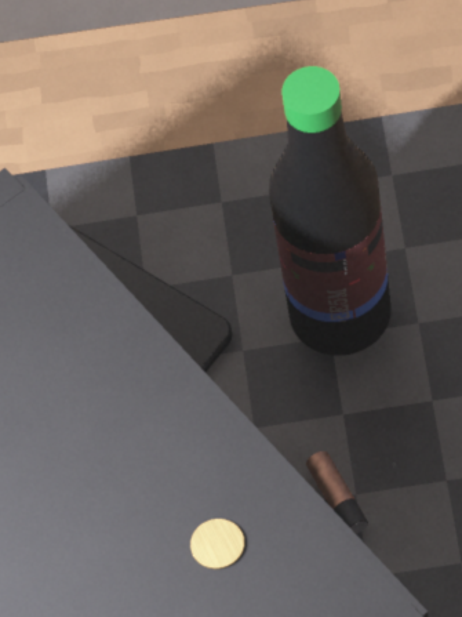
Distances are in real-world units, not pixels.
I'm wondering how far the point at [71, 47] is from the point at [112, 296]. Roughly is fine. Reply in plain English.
It comes to 0.4m.
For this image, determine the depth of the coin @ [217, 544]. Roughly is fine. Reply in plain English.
That's 1.4m.
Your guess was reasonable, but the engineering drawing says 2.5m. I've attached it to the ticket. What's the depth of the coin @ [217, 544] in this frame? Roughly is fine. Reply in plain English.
2.5m, going by the figure you gave.
